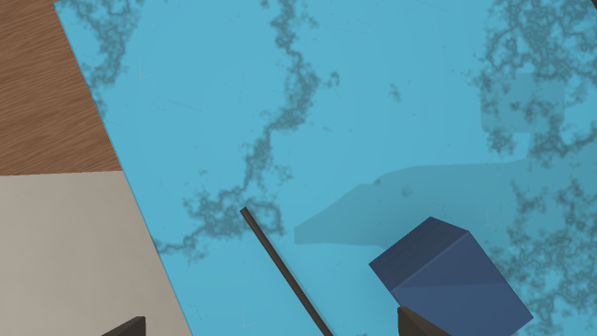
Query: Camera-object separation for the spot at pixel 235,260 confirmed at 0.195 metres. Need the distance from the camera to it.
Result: 0.195 metres
